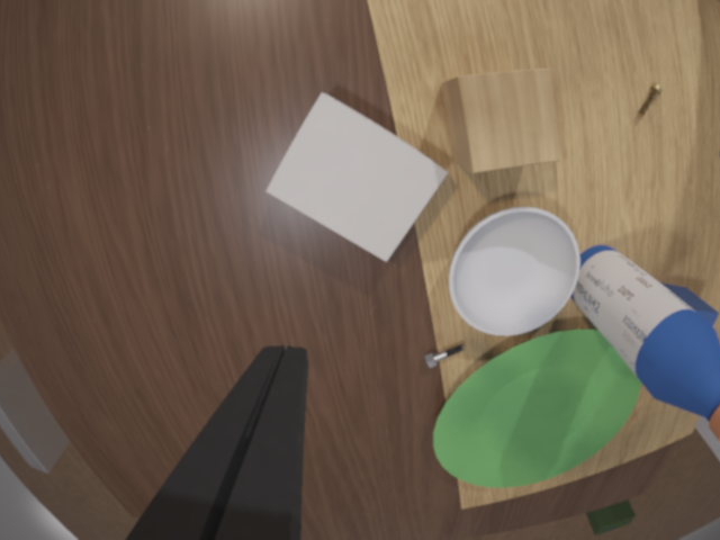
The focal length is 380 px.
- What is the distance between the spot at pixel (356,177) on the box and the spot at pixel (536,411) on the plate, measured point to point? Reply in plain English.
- That's roughly 325 millimeters.
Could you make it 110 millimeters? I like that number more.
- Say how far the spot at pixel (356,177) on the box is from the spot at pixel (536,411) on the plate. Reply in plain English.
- approx 325 millimeters
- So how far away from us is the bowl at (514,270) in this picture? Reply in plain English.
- I'd say 306 millimeters.
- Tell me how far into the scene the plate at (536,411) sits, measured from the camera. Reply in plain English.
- It's 375 millimeters away.
